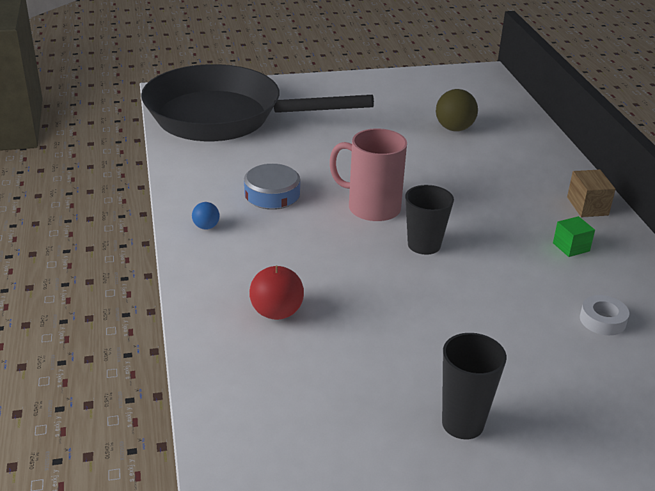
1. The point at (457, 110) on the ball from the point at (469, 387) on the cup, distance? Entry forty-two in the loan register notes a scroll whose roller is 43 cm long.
70.7 cm
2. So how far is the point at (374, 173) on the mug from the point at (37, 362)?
141.4 cm
